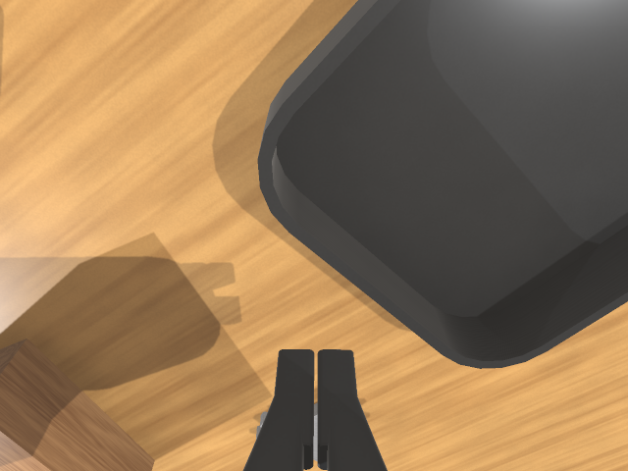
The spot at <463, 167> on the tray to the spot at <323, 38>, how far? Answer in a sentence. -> The distance from the spot at <463, 167> on the tray to the spot at <323, 38> is 6.9 centimetres.
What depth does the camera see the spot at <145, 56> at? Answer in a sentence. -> The range from the camera to the spot at <145, 56> is 14.6 centimetres.
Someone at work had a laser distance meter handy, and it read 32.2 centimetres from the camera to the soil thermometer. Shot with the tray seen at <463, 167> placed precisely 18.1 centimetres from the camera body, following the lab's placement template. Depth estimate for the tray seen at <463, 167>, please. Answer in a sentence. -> The camera is separated from the tray seen at <463, 167> by 18.1 centimetres.
